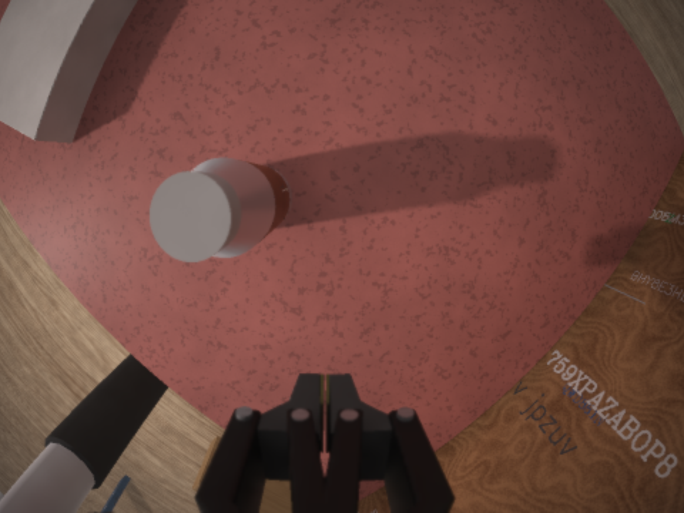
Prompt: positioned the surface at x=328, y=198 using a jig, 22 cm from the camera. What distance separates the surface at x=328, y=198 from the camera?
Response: 22 cm

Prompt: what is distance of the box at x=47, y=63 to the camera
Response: approx. 14.2 cm

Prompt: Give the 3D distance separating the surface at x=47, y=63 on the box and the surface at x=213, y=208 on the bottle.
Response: approx. 21.4 cm

